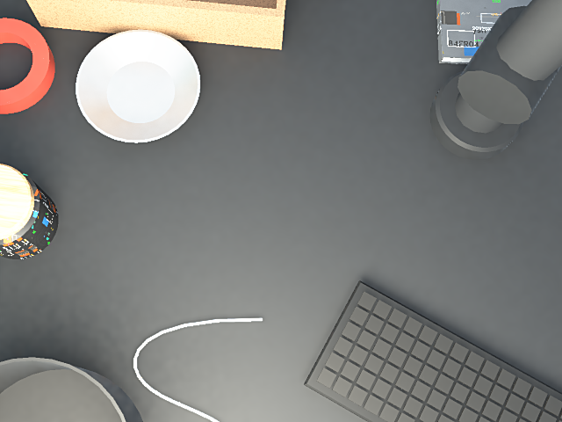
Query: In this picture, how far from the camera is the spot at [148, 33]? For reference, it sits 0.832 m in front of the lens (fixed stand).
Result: 0.832 m
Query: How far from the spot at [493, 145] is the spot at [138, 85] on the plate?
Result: Approx. 0.428 m
